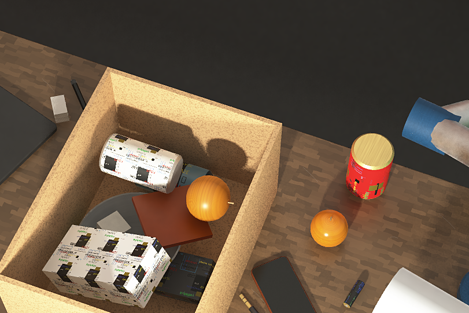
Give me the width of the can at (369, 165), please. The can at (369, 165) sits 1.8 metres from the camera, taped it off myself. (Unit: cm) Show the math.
Depth ≈ 180.0 cm, as given
Opposite edges: (348, 160), (390, 171)
Size in pixels = √((390 − 348)² + (171 − 160)²) = 43 px
Focal length ≈ 1070 px
True size = depth × size in pixels ÷ focal length = 180.0 × 43 ÷ 1070 = 7.2 cm
